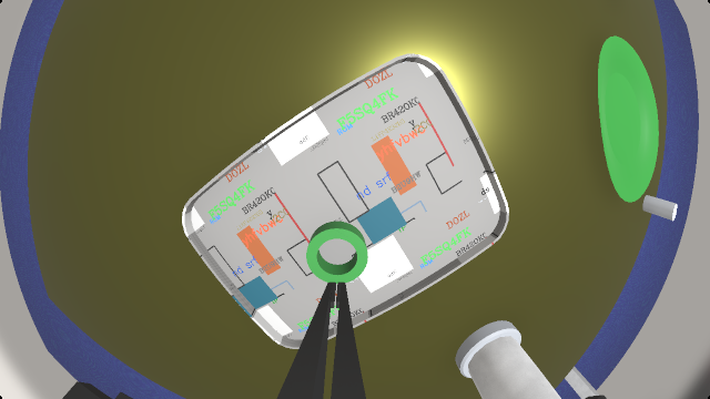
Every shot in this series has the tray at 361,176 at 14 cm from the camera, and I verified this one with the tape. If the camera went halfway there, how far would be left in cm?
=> 7 cm.
